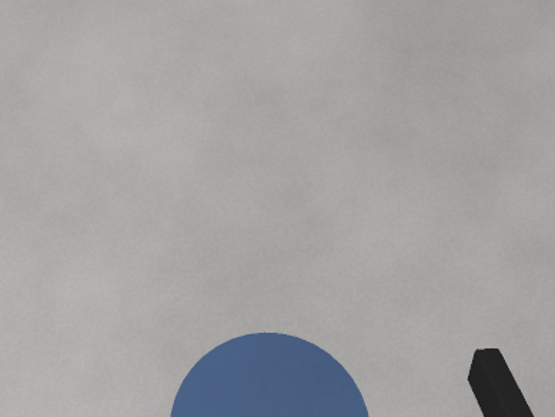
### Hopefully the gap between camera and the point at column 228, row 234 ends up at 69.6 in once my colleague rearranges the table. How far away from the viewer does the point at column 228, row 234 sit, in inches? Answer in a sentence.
It's about 7.4 in away.

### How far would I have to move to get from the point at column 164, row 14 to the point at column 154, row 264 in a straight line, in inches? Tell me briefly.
Close to 3.2 in.

